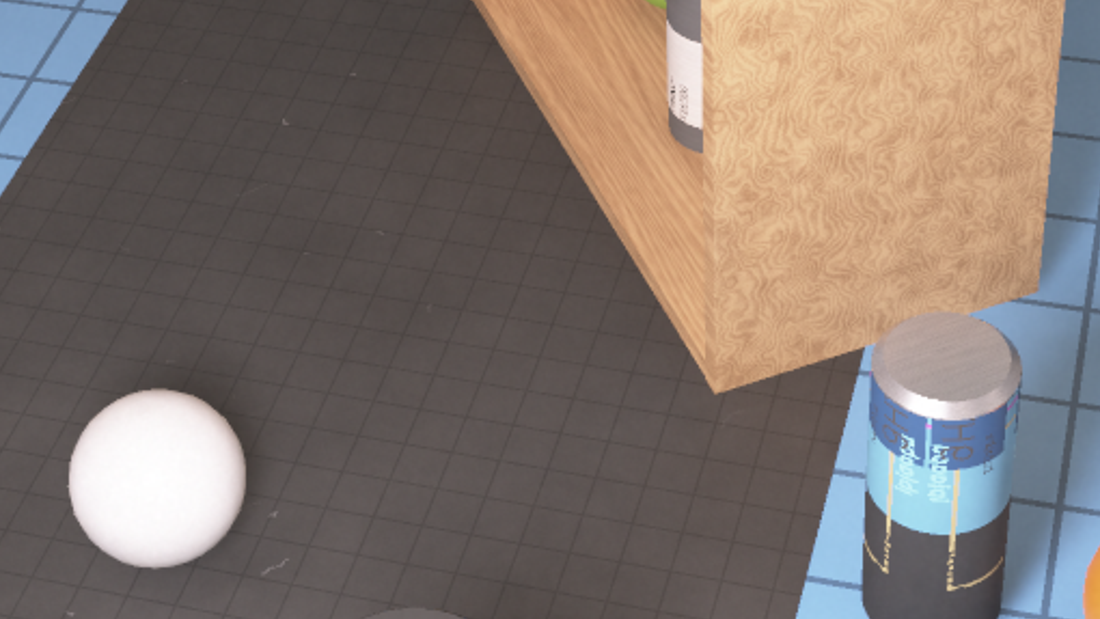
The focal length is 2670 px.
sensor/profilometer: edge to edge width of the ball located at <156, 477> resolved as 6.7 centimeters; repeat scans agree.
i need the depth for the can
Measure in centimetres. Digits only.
94.6

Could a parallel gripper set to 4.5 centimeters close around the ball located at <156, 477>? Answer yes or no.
No.

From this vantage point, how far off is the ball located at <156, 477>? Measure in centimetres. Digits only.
101.6

